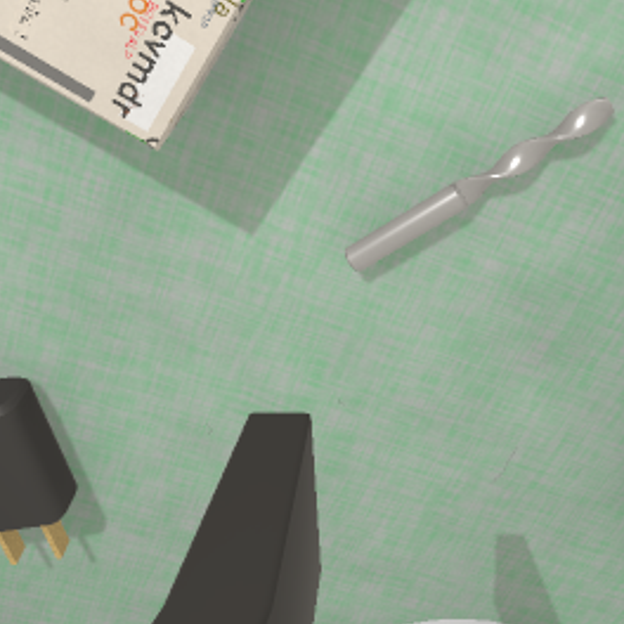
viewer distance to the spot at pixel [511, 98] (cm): 17
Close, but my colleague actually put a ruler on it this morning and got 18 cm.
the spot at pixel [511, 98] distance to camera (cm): 18
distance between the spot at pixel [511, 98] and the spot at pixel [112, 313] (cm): 12
